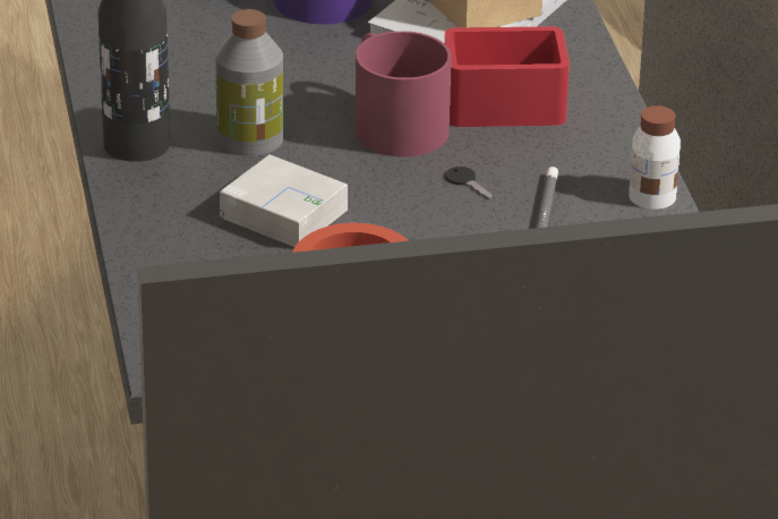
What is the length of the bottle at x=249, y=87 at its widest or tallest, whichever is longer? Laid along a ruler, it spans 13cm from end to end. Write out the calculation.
Actual size ≈ 13.0 cm (as stated)
There's nothing to calculate: the length is 13.0 cm.
